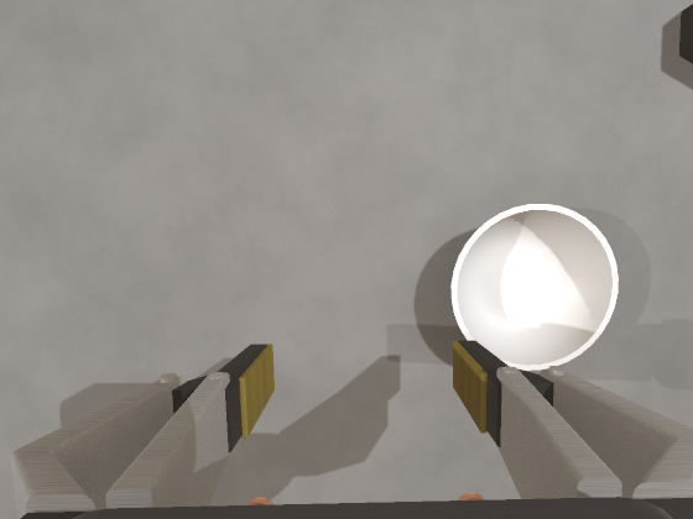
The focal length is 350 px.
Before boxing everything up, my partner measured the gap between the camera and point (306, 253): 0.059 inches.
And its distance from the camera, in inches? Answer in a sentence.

About 7.7 inches, going by the photo. Is 0.059 inches a typo?

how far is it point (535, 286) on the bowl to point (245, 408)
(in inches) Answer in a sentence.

That's roughly 6.4 inches.

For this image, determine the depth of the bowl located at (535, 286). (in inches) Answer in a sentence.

The camera is 7.4 inches from the bowl located at (535, 286).

